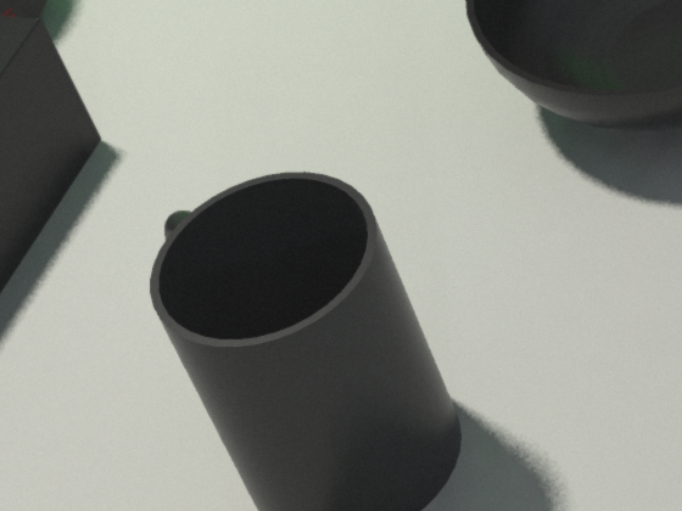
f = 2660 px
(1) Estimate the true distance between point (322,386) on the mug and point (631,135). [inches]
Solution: Around 8.1 inches.
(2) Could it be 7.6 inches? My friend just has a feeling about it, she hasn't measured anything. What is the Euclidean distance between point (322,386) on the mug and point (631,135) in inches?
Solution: Roughly 8.1 inches in a straight line.
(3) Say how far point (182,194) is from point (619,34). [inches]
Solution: About 7.1 inches apart.
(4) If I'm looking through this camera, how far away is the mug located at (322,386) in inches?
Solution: I'd say 32.9 inches.
